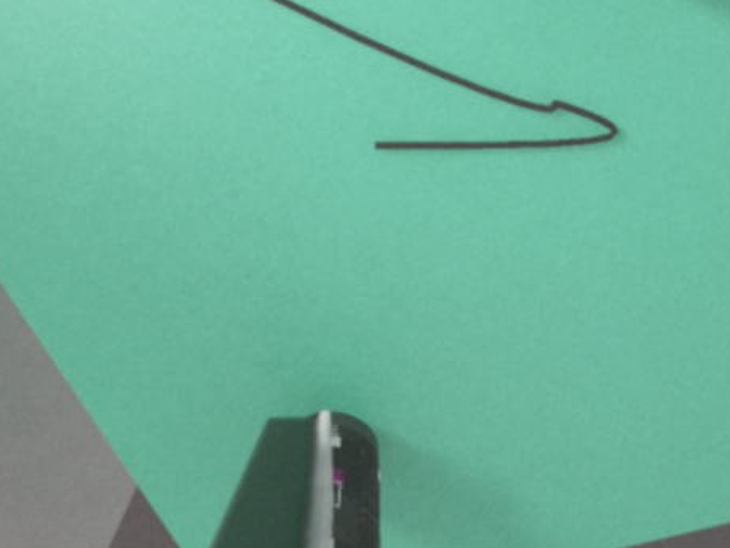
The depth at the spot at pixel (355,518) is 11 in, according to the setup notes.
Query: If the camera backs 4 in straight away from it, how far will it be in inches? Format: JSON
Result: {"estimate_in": 15}
